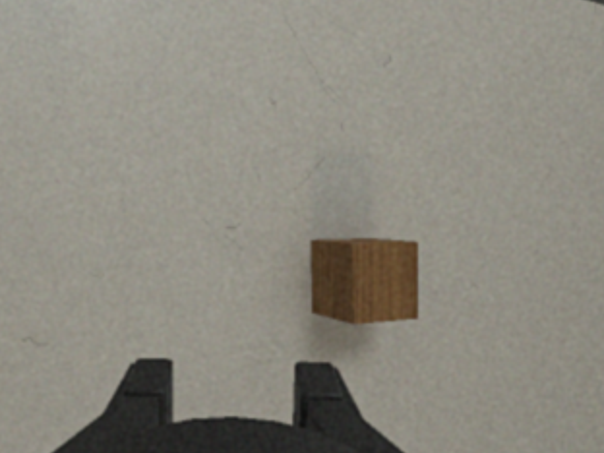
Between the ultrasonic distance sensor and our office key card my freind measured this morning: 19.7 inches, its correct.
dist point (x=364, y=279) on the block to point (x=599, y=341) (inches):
7.1
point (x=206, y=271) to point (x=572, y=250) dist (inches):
8.2
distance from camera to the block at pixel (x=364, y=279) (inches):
11.2
